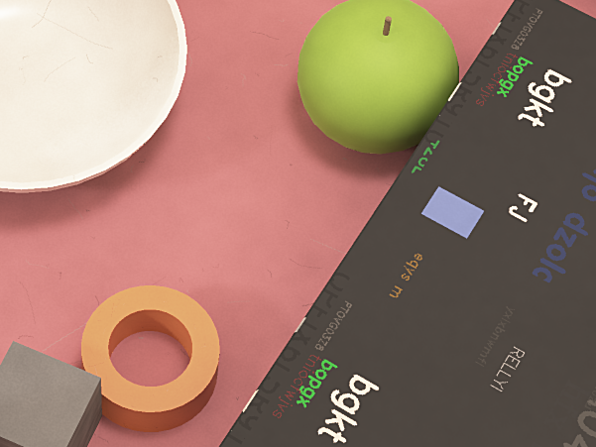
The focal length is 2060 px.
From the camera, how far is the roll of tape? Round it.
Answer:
The camera sees the roll of tape at a depth of 79 cm.
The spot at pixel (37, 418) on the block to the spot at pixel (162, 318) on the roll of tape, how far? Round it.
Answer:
The straight-line distance between the spot at pixel (37, 418) on the block and the spot at pixel (162, 318) on the roll of tape is 7 cm.
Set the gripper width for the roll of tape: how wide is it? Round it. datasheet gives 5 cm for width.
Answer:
The physical width of the roll of tape comes out to 5 cm.
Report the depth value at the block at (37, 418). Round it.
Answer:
The z-distance from the camera to the block at (37, 418) is 72 cm.
